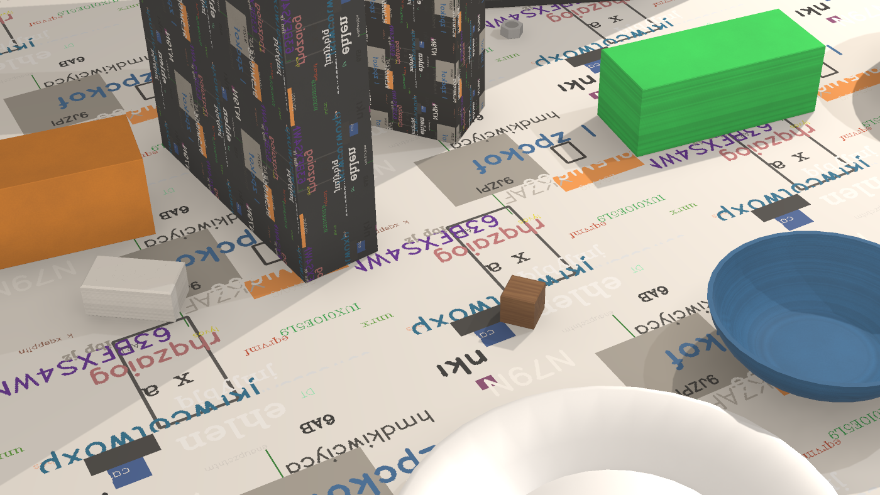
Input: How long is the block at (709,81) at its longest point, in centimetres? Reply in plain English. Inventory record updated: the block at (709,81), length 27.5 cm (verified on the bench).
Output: 27.5 cm, going by the figure you gave.
